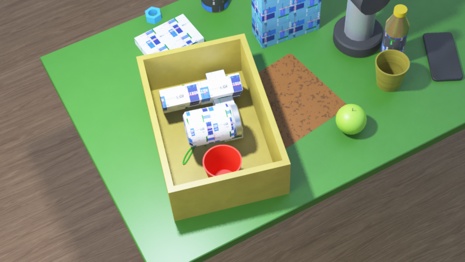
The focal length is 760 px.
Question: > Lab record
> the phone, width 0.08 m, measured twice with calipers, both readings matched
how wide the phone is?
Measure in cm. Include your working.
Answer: True span = 8.0 cm (from the question)
So the width is 8.0 cm.
